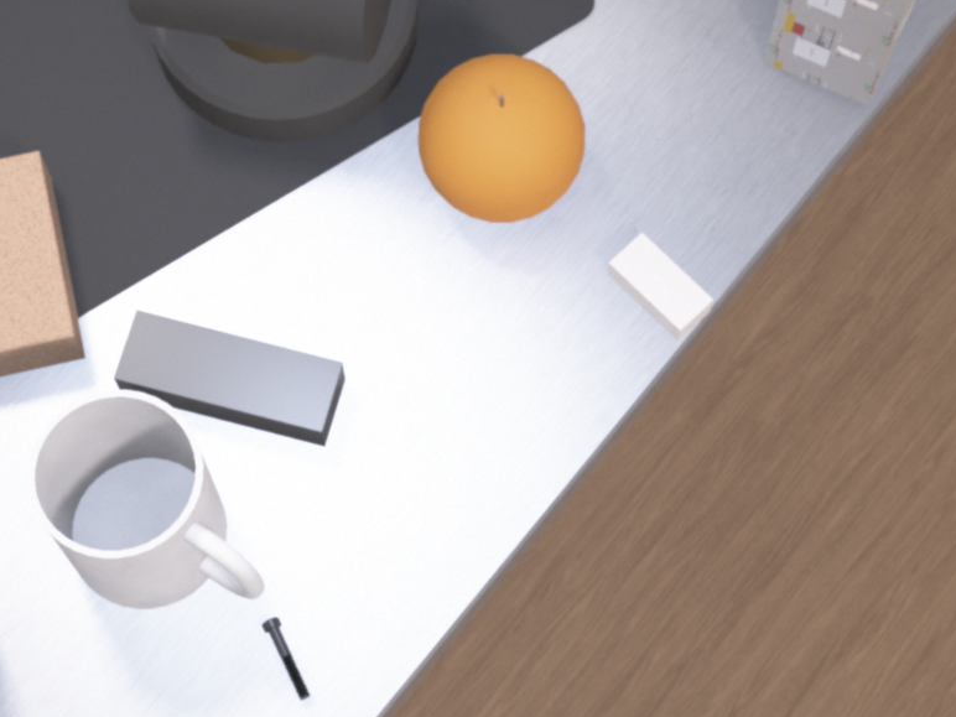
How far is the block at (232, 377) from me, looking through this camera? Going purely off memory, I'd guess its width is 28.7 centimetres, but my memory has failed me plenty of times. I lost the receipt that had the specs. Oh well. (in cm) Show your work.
True span ≈ 4.2 cm
Endpoints: (219, 418), (240, 336)
Span in the image = sqrt((240 - 219)^2 + (418 - 336)^2) = 85 px
Focal length ≈ 2270 px
Depth = focal length * true span / span in the image = 2270 * 4.2 / 85 = 112.2 cm
